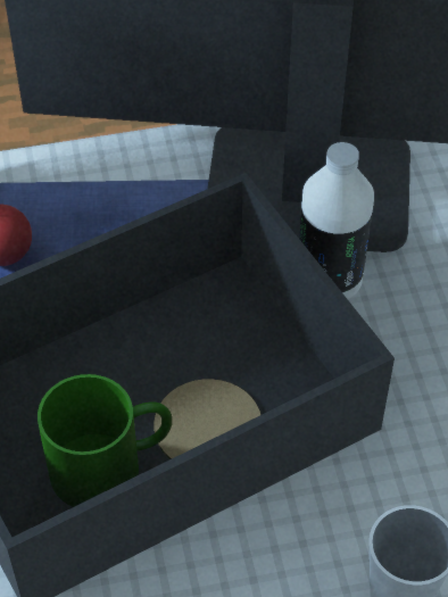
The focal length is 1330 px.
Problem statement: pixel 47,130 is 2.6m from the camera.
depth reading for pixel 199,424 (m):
1.194
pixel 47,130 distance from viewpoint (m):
2.6
